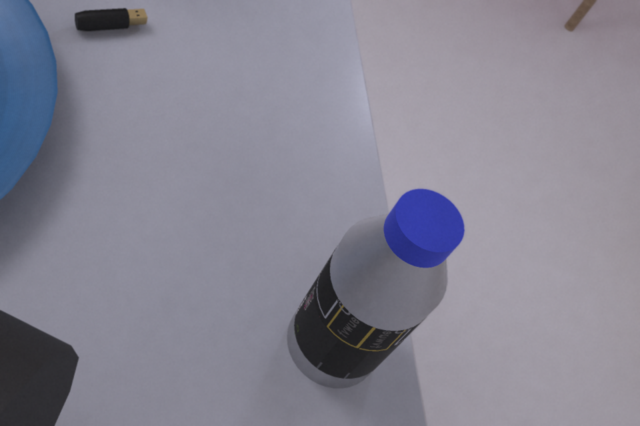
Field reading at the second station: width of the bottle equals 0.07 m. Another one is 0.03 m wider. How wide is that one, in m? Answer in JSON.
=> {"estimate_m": 0.1}
